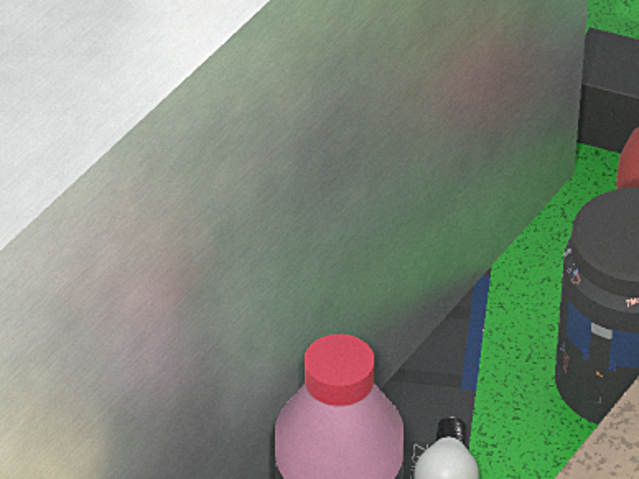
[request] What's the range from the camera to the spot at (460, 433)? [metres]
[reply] The depth is 1.356 metres.
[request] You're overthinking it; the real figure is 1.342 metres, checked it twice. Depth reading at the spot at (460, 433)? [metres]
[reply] That's 1.342 metres.
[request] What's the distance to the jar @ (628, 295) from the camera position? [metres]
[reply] The depth is 1.3 metres.
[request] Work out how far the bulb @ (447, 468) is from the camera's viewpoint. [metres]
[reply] 1.315 metres.
